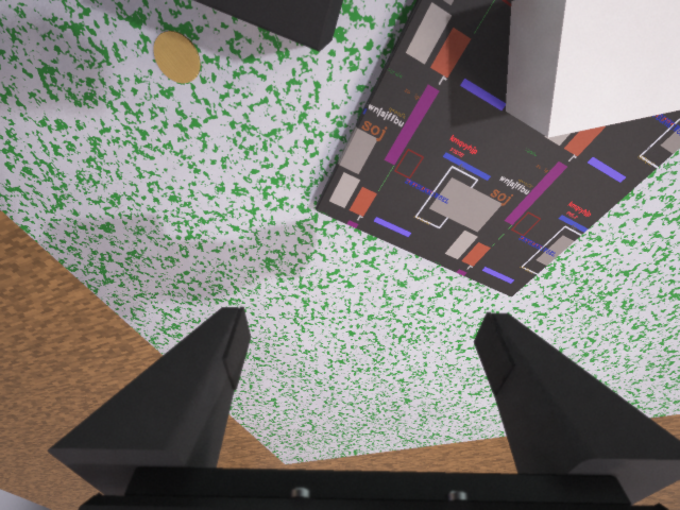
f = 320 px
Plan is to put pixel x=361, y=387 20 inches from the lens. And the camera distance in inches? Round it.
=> 14
